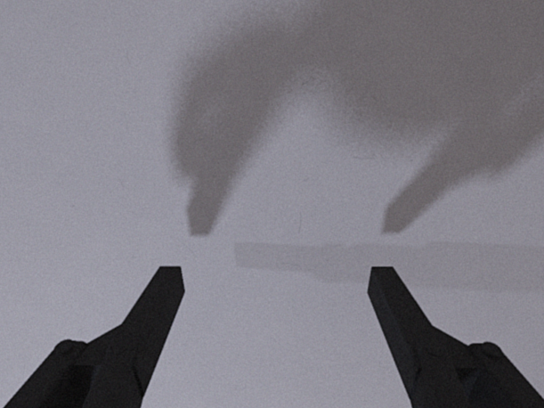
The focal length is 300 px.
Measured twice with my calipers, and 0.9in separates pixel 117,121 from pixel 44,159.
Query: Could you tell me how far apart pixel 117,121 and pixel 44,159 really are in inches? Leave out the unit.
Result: 0.9
